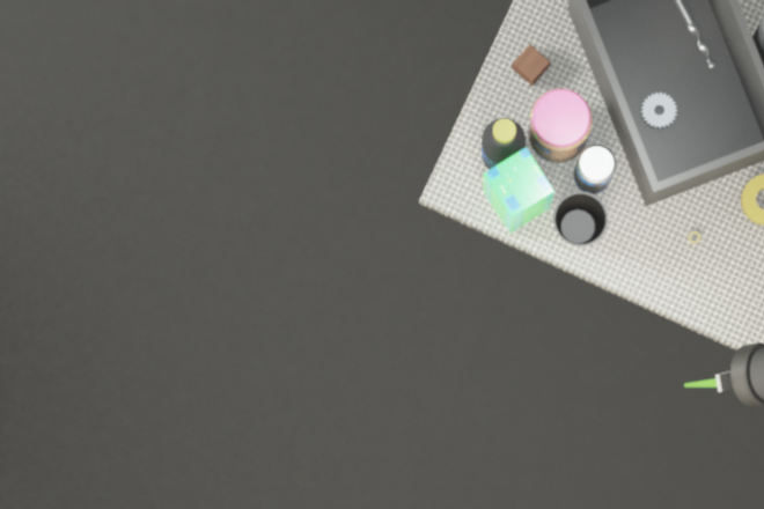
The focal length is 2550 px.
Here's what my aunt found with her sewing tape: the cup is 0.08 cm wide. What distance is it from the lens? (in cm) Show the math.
0.08 cm can't be right, so I'll go by the picture.
True size: about 7.7 cm
Edge pixels: (553, 219), (607, 219)
Size in the image = 607 - 553 = 54 px
Distance from the camera = focal length * true size / size in the image = 2550 * 7.7 / 54 = 363.6 cm
